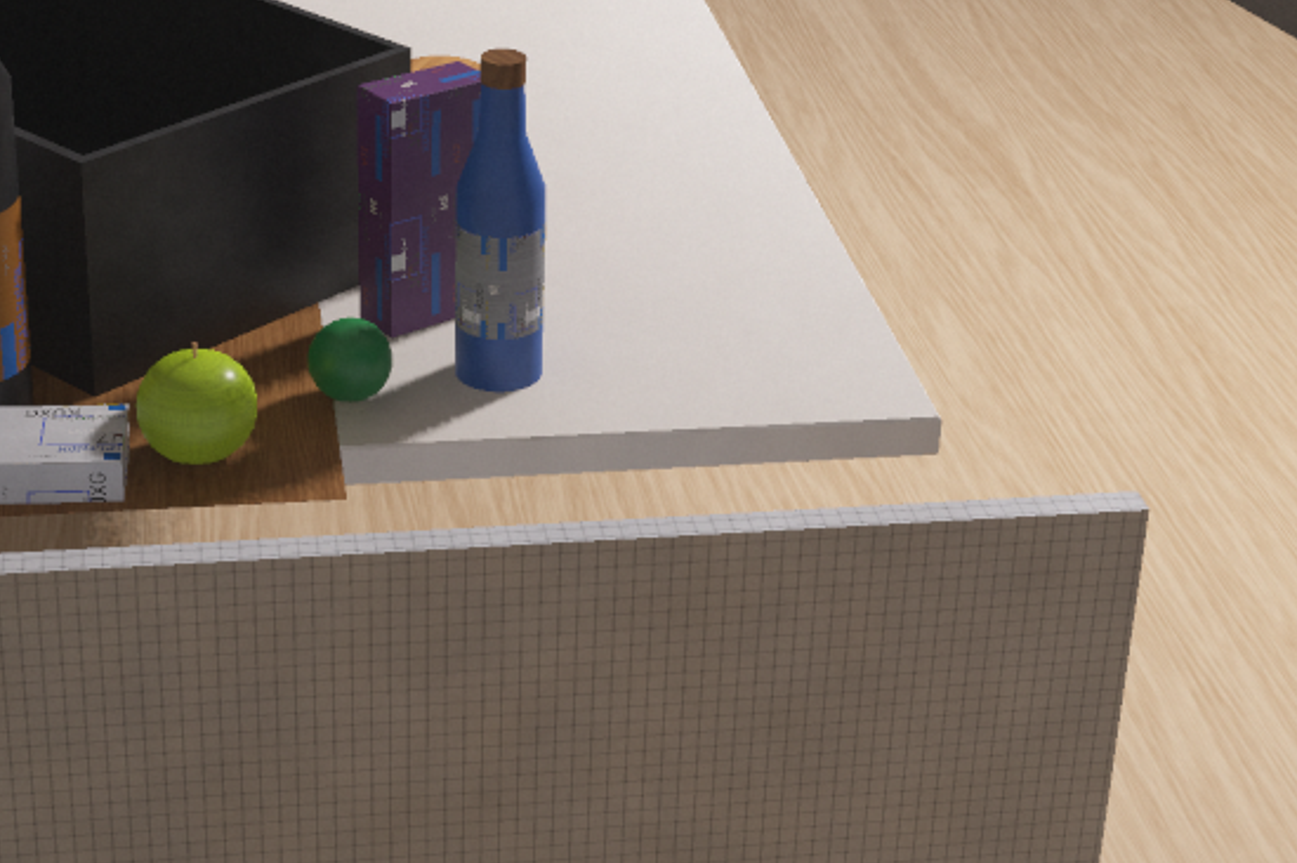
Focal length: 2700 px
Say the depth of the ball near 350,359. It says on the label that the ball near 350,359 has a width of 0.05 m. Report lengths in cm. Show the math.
True span = 5.0 cm (given)
Edge pixels: (310, 360), (392, 360)
Span in pixels = 392 − 310 = 82 px
Depth = focal length × true span / span in pixels = 2700 × 5.0 / 82 = 164.6 cm
